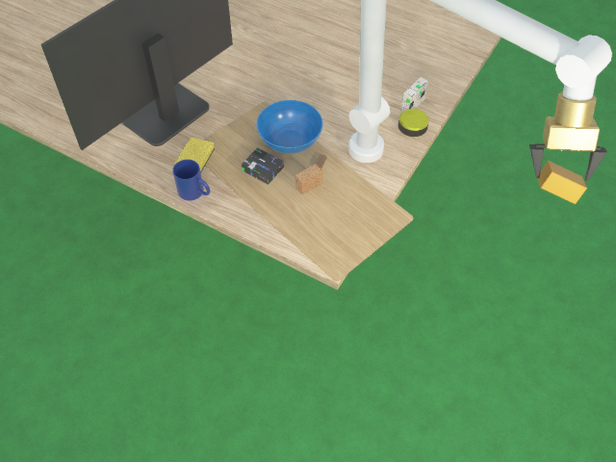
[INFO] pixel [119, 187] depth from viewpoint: 2.9 m
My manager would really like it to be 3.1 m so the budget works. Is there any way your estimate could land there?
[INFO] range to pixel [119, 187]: 2.9 m
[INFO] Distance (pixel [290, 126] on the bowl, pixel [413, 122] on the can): 0.3 m
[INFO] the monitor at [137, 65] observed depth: 1.9 m
